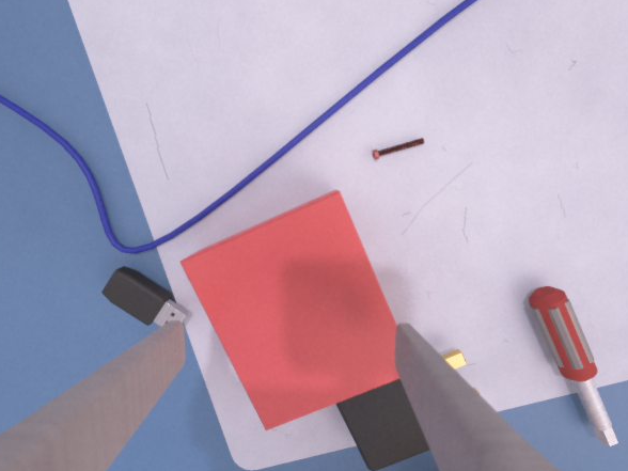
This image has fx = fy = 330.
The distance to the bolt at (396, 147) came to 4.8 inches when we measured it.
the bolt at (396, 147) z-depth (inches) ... 4.8
